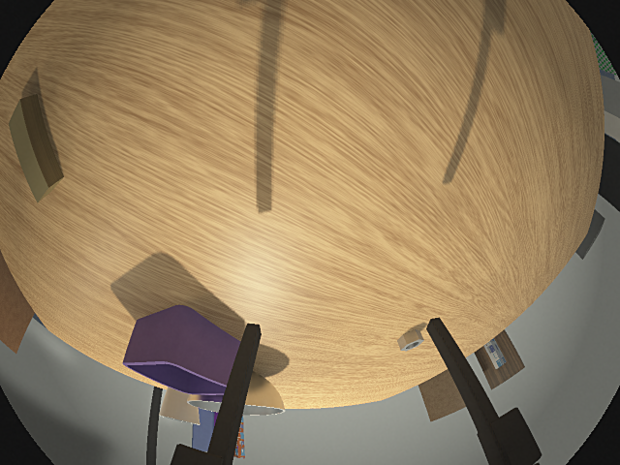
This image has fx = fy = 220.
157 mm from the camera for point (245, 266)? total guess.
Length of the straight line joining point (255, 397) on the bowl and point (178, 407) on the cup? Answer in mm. approx 239 mm
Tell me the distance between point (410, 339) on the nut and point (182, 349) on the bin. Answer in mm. 268 mm
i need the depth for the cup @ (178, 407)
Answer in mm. 264 mm, roughly.
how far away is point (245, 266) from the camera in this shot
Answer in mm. Depth: 144 mm.
